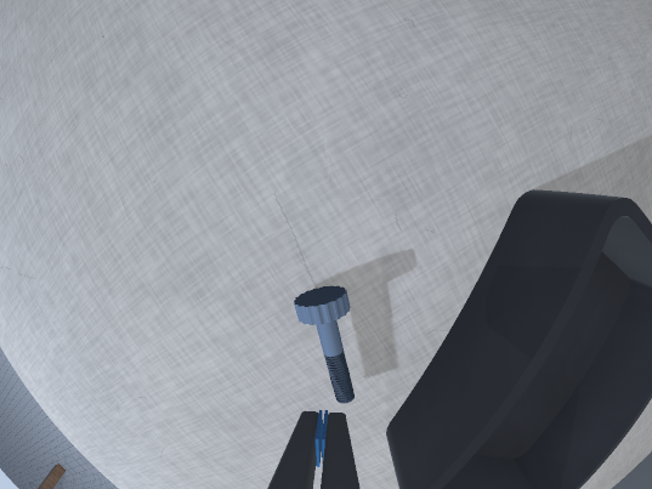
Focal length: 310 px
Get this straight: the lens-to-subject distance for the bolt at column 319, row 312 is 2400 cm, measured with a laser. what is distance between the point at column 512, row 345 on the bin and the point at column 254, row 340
12.2 cm
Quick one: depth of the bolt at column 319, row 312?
I think there's been a mix-up: it looks like 12.4 cm, not 2400 cm.
